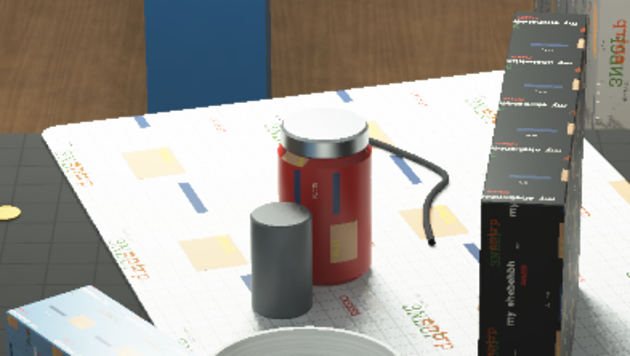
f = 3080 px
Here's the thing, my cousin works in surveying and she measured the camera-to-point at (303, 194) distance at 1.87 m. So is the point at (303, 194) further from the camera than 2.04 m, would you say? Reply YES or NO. NO
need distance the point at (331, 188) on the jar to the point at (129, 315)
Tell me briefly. It comes to 0.19 m.
